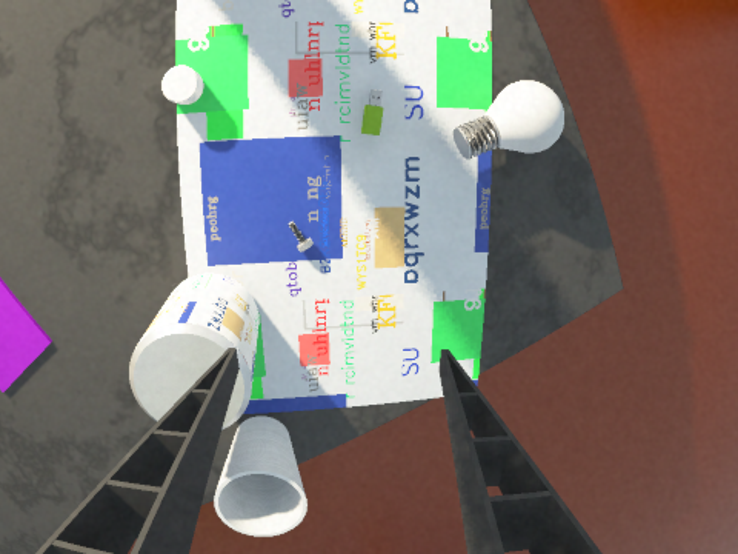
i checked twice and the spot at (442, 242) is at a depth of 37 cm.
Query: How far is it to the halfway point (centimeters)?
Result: 18.5 centimeters
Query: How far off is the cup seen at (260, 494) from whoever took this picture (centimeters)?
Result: 35.6 centimeters
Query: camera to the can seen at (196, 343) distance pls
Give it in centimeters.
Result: 24.6 centimeters
